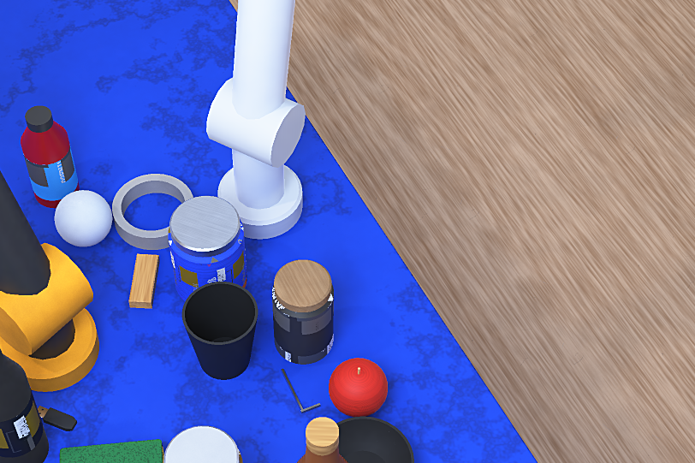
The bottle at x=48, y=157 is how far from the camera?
1.59 m
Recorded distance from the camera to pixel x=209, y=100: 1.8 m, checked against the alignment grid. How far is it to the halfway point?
0.9 m
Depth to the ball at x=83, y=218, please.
1.6 m
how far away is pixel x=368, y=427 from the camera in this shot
1.49 m
